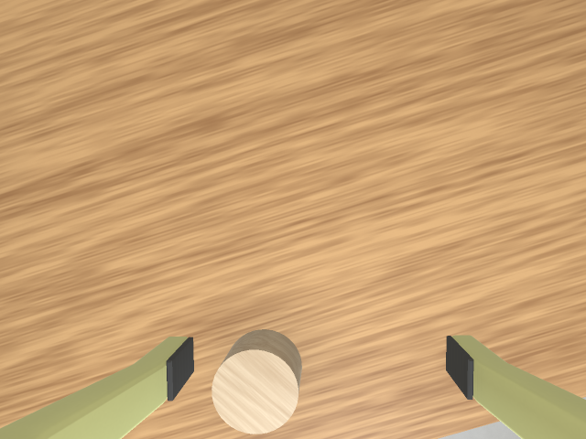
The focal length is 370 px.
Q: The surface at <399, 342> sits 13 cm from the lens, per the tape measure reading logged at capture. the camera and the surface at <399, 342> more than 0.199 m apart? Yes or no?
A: No.
